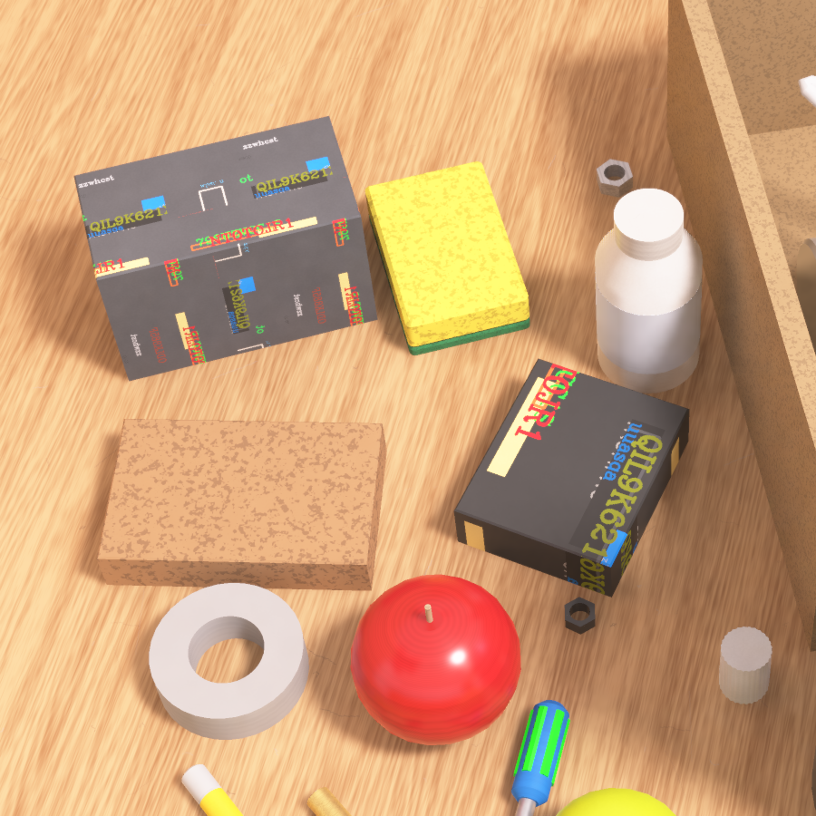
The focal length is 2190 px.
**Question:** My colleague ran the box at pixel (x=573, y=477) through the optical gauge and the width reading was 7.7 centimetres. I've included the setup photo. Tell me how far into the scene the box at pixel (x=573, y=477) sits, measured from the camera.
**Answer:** Depth: 95.1 centimetres.

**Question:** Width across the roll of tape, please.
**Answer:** 6.4 centimetres

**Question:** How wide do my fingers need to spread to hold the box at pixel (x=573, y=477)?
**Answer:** The answer is 7.7 centimetres.

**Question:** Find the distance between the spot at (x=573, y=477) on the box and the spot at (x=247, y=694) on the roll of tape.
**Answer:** 16.8 centimetres

